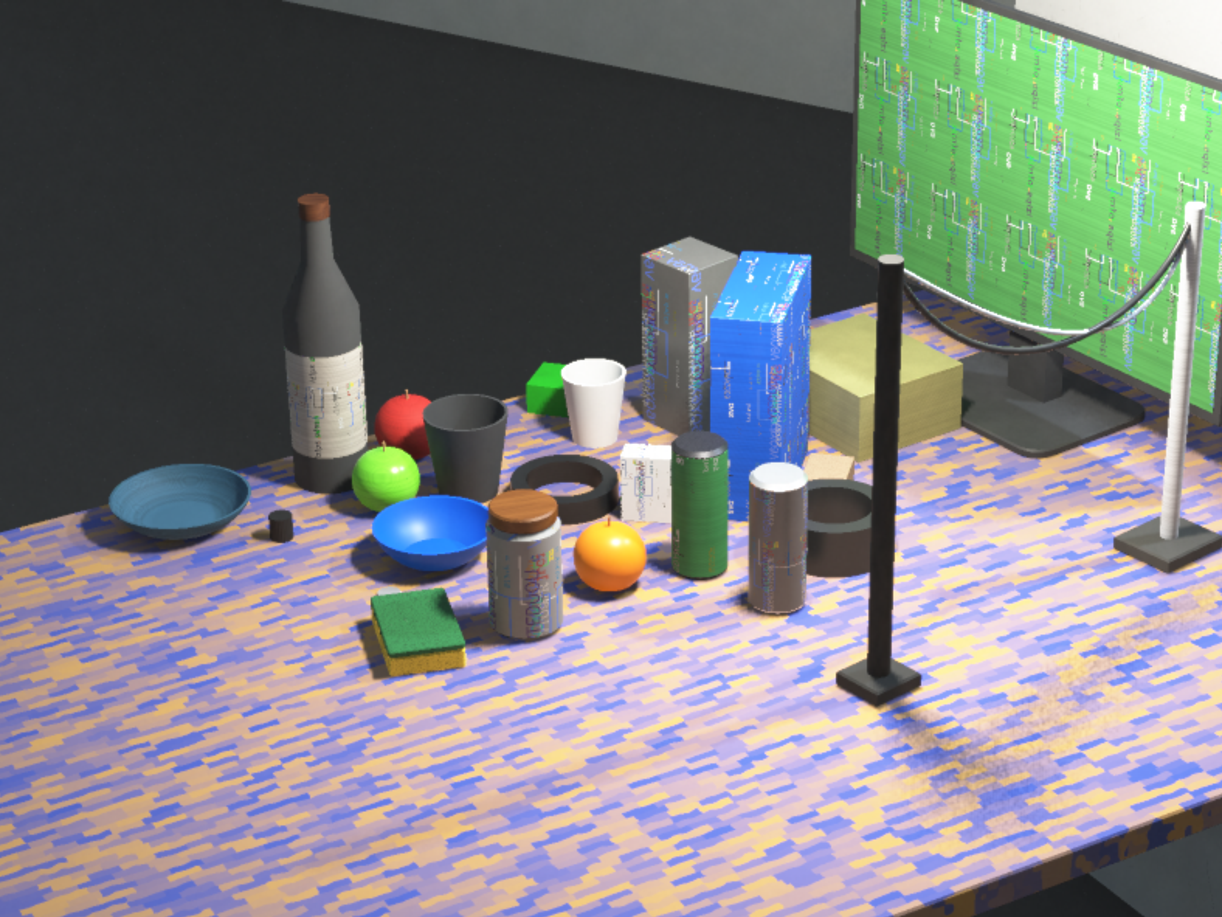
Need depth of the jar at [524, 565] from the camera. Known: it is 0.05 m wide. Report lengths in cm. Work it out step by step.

Actual size = 5.0 cm (from the question)
Endpoints: (488, 565), (561, 563)
Size in the image = sqrt((561 - 488)^2 + (565 - 563)^2) = 73 px
Focal length ≈ 2890 px
Depth = focal length * actual size / size in the image = 2890 * 5.0 / 73 = 197.9 cm
